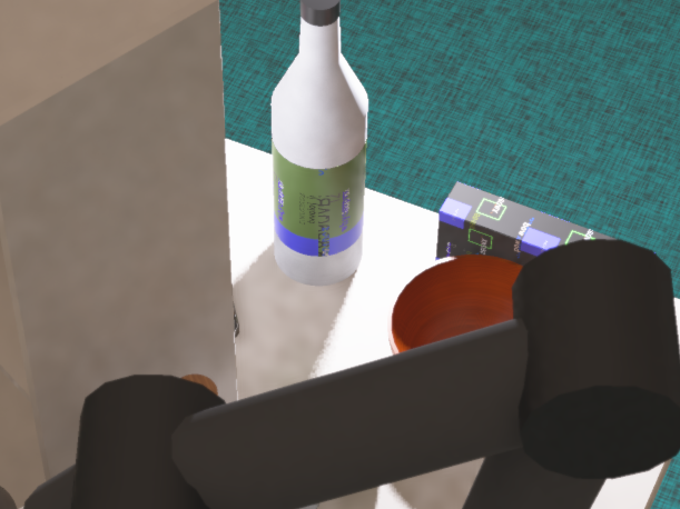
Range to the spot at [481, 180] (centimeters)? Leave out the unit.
294
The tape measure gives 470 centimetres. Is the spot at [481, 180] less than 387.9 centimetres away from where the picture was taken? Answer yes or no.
no
